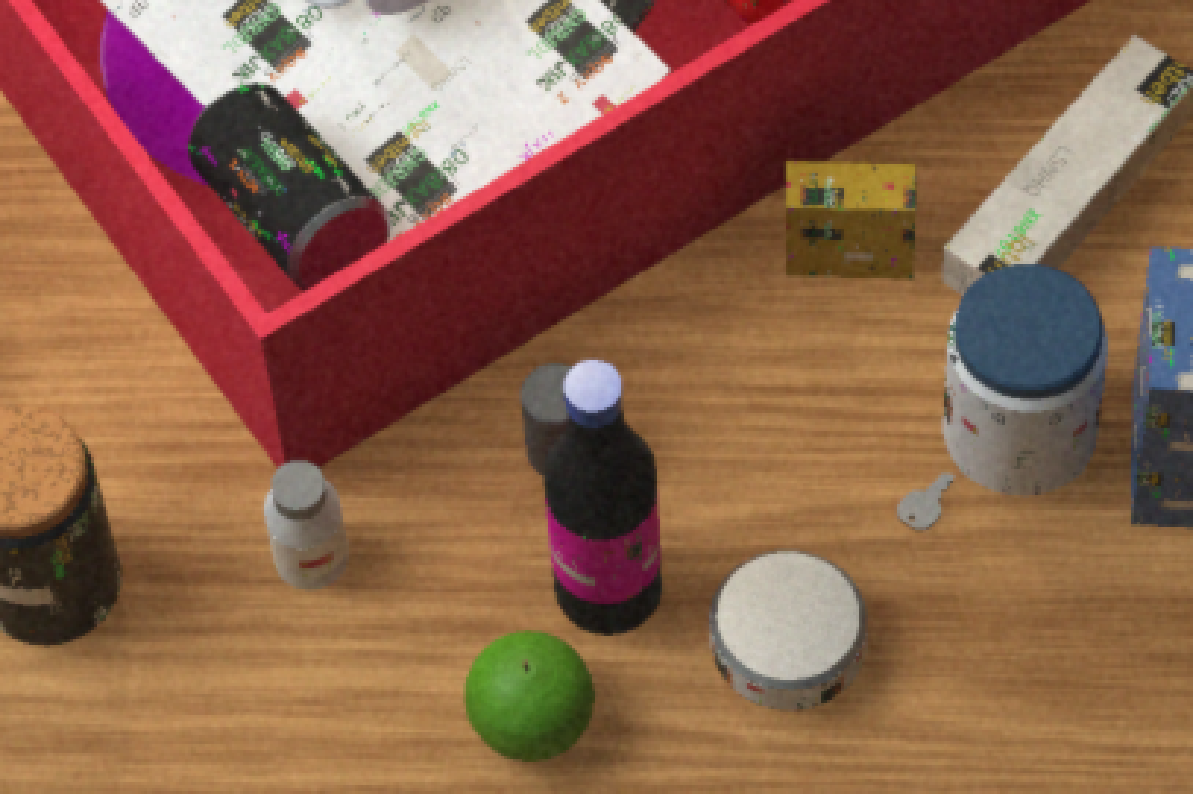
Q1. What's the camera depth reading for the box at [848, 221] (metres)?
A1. 2.55

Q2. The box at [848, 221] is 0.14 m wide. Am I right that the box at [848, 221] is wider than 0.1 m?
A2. Yes

